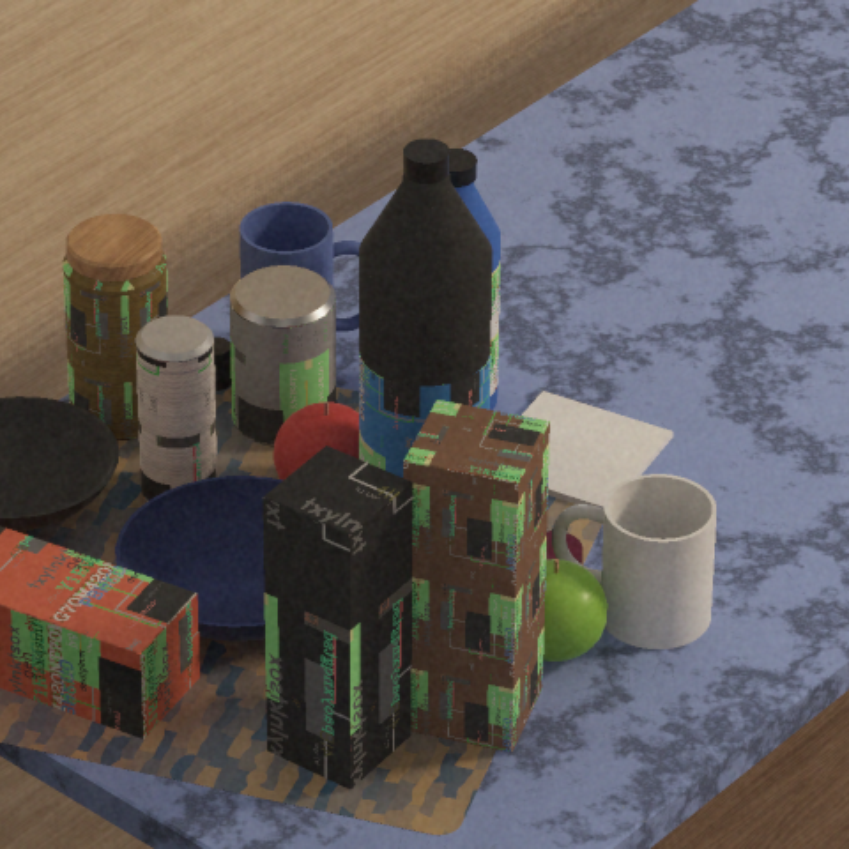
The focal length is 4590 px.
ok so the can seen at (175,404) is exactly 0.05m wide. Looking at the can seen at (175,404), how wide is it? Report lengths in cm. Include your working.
Physical size = 5.0 cm, as given
So the width is 5.0 cm.
